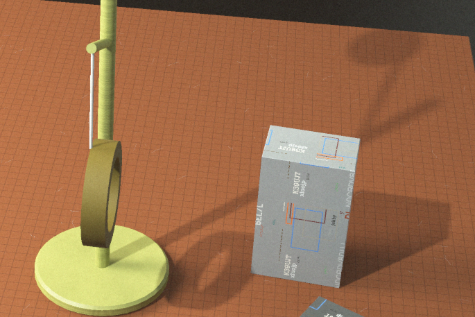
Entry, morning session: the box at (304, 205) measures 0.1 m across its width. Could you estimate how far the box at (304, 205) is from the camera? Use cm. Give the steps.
Real size = 10.0 cm, as given
Opposite edges: (258, 200), (349, 212)
Apparent size = √((349 − 258)² + (212 − 200)²) = 92 px
Focal length ≈ 1390 px
Distance from the camera = focal length × real size ÷ apparent size = 1390 × 10.0 ÷ 92 = 151.1 cm
